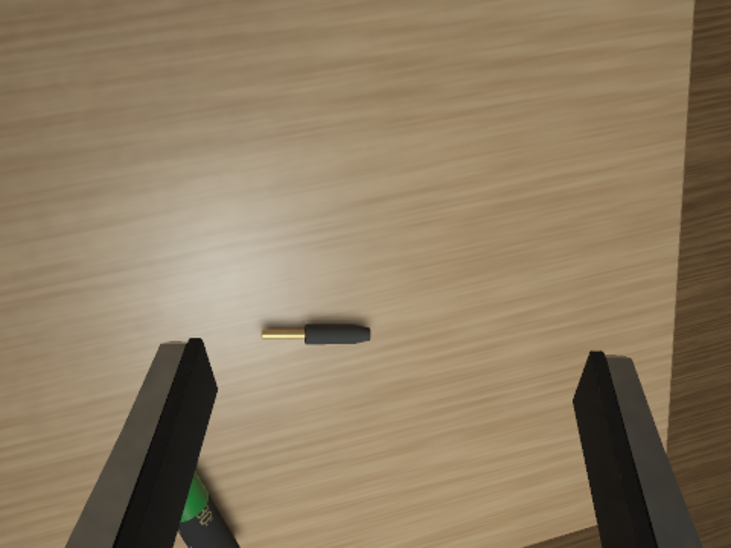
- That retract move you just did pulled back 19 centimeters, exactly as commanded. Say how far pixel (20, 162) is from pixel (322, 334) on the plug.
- 12.4 centimeters
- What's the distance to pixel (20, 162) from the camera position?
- 22.1 centimeters
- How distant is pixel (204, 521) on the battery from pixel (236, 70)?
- 18.6 centimeters
